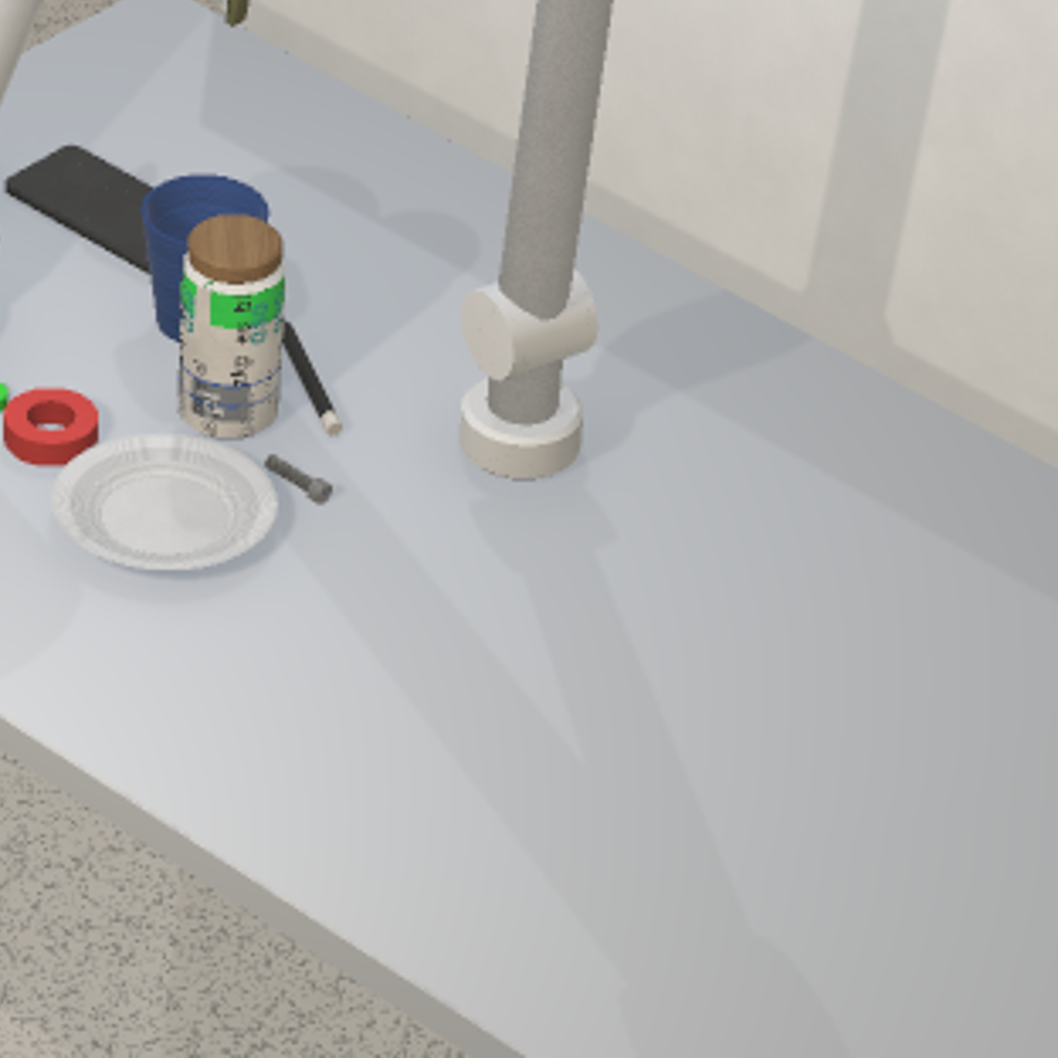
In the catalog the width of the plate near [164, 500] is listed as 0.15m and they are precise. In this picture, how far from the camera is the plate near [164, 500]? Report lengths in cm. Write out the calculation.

True span = 15.0 cm (from the question)
Edge pixels: (52, 501), (276, 501)
Span in the image = 276 - 52 = 224 px
Focal length ~ 5900 px
Distance from the camera = focal length * true span / span in the image = 5900 * 15.0 / 224 = 395.1 cm
